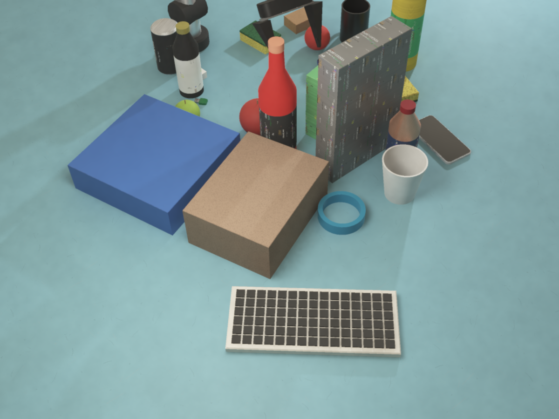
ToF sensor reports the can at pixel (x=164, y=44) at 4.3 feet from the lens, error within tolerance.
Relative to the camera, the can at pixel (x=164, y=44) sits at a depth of 4.3 feet.
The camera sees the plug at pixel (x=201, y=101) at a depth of 4.3 feet.
